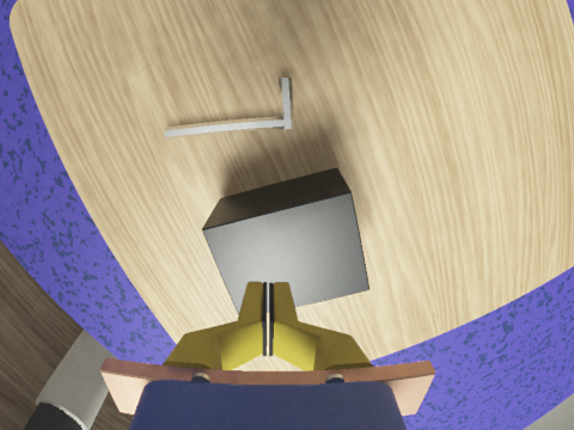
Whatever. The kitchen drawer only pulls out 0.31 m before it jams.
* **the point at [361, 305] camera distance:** 0.25 m
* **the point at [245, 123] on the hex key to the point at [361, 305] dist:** 0.16 m
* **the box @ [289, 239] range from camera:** 0.17 m
